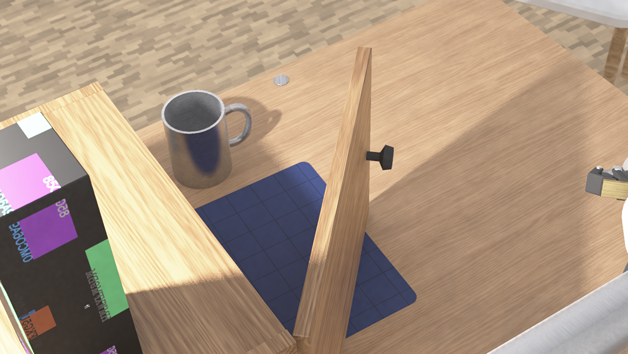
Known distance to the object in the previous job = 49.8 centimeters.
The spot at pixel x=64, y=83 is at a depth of 241.3 centimeters.
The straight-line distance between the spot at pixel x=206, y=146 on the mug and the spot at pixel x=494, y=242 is 35.4 centimeters.
